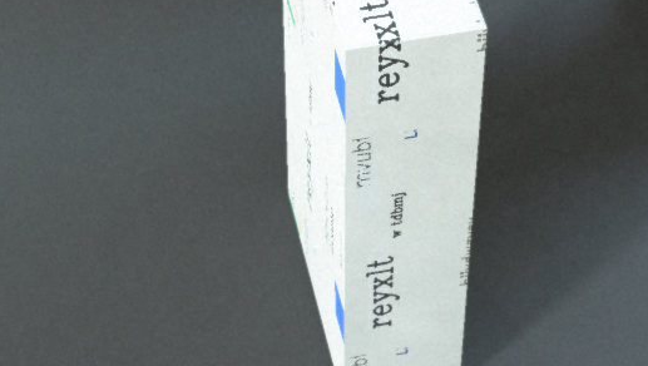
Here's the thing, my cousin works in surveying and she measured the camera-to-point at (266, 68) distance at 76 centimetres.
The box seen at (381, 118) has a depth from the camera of 56.1 centimetres.
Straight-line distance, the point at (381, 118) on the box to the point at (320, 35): 3.5 centimetres.
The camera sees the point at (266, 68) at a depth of 76 centimetres.
